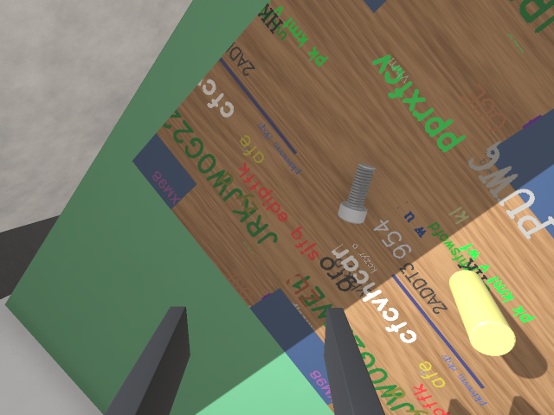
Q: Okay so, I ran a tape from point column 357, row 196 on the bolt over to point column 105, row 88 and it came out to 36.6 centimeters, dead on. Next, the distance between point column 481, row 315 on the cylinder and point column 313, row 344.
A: 14.8 centimeters.
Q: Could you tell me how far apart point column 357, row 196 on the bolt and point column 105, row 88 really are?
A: 36.6 centimeters.
